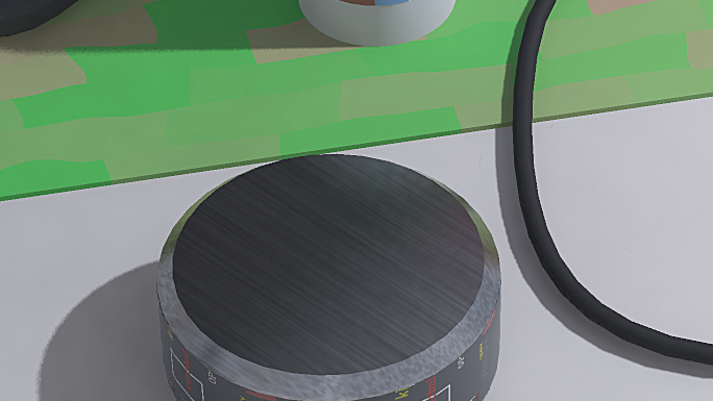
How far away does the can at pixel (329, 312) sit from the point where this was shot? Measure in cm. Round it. approx. 77cm
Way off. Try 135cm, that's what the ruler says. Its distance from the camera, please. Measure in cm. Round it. 135cm
